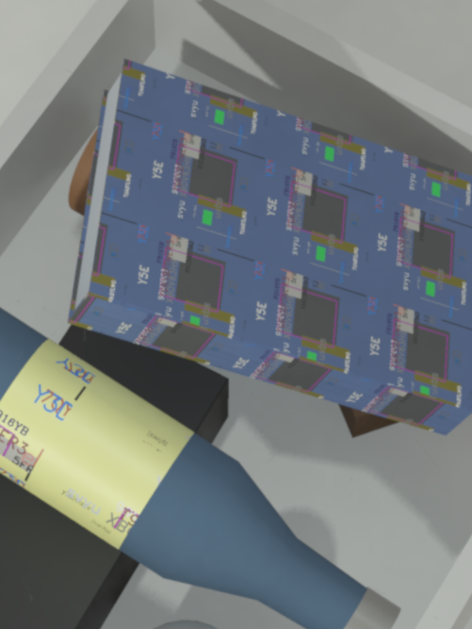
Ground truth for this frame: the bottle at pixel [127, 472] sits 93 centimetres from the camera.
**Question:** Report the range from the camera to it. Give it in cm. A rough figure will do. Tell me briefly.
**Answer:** Depth: 93 centimetres.

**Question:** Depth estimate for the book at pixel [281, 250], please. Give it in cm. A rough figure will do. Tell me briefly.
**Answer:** Depth: 98 centimetres.

